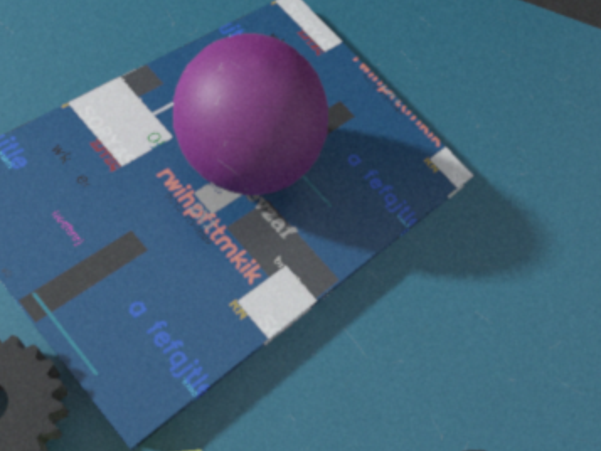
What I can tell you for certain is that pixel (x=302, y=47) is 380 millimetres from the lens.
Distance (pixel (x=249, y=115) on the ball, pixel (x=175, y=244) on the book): 81 millimetres
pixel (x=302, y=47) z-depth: 380 millimetres
